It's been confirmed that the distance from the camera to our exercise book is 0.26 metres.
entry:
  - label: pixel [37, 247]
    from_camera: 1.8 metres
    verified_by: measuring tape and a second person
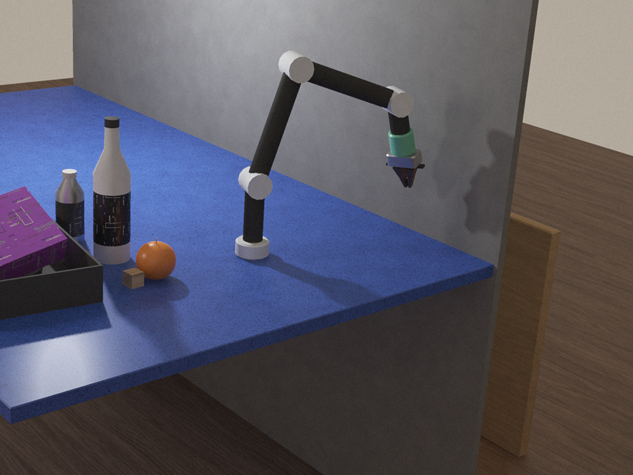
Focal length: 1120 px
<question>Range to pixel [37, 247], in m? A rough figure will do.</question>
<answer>1.8 metres</answer>
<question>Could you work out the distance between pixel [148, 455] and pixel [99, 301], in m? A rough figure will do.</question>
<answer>0.9 metres</answer>
